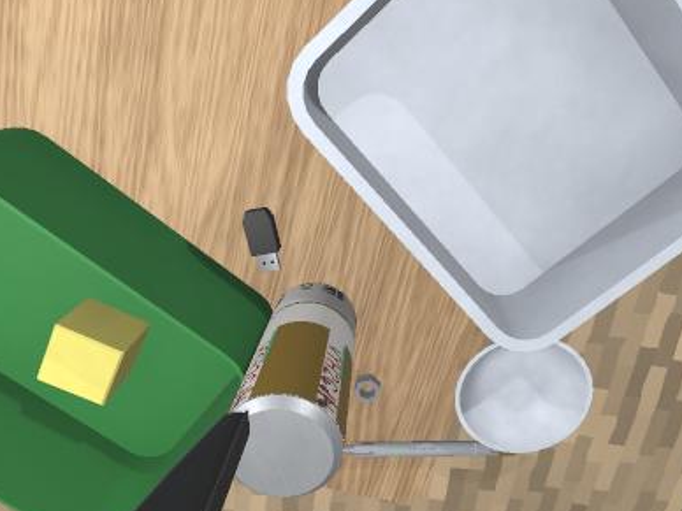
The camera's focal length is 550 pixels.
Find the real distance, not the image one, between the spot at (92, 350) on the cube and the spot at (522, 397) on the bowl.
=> 27.1 centimetres
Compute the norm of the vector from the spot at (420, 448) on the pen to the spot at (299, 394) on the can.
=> 18 centimetres
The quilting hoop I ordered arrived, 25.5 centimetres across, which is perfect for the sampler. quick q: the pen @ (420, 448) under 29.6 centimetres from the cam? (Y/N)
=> N
